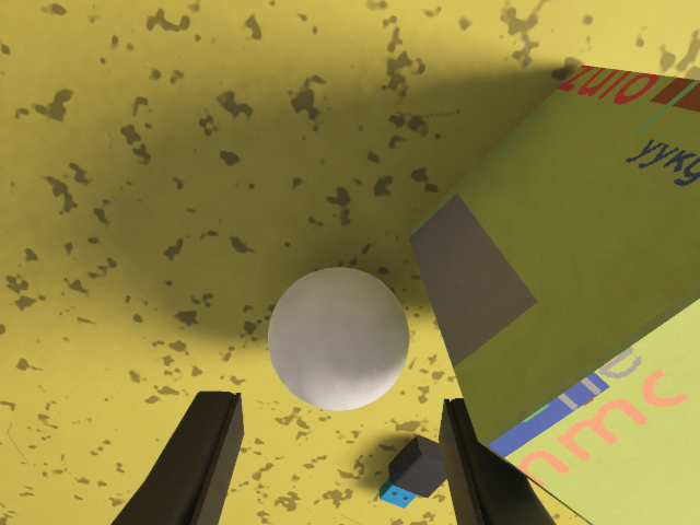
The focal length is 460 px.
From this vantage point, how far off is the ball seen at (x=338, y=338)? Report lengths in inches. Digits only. 4.4
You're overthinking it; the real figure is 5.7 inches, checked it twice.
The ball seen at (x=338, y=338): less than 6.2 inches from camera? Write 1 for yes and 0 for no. 1
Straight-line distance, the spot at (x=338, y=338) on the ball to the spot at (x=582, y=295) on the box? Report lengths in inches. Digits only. 3
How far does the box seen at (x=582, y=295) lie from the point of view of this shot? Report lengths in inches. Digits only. 3.6
